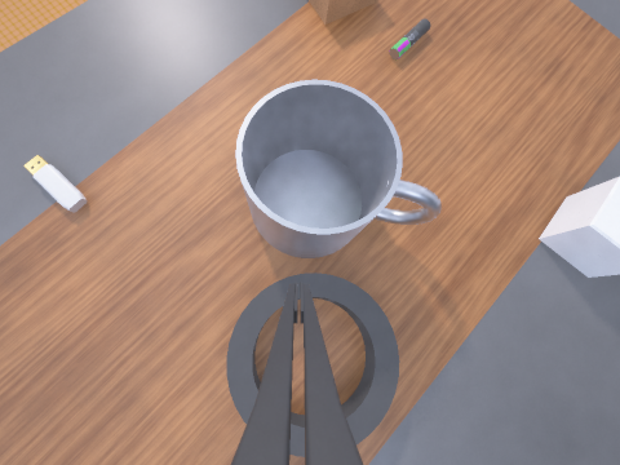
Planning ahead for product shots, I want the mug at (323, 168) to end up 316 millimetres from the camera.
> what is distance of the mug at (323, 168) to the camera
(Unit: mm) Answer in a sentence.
Along the camera's viewing axis, the mug at (323, 168) is 253 millimetres out.
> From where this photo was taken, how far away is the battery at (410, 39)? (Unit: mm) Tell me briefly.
The depth of the battery at (410, 39) is 280 millimetres.
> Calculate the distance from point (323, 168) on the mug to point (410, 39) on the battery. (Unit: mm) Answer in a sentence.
The Euclidean distance from point (323, 168) on the mug to point (410, 39) on the battery measures 138 millimetres.
